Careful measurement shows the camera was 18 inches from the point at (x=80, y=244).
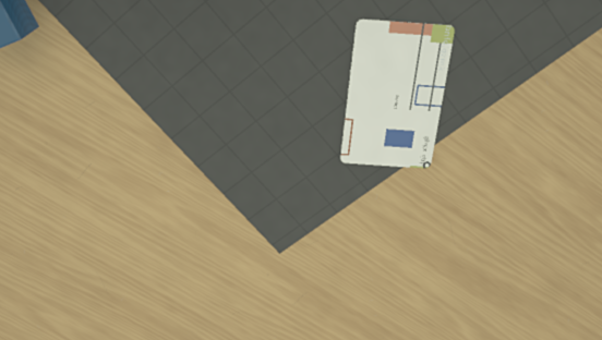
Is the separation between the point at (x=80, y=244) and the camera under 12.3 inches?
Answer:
No.
